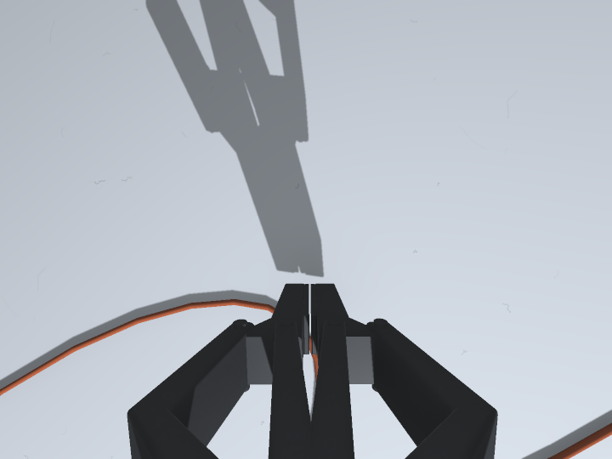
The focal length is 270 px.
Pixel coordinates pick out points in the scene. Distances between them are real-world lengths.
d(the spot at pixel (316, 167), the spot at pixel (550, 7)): 14.8 centimeters
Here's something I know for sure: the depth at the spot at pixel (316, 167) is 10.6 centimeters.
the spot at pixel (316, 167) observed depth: 10.6 centimeters
